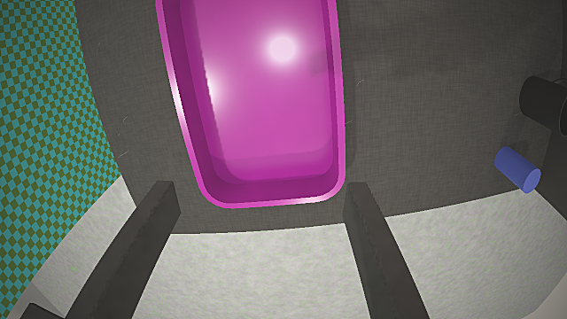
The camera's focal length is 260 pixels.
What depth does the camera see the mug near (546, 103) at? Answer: 211 mm.
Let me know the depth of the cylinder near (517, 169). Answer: 262 mm.
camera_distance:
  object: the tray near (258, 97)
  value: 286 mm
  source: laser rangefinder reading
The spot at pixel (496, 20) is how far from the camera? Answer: 221 mm.
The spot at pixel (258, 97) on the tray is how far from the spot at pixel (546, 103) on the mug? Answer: 397 mm.
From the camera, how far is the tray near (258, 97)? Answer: 286 mm.
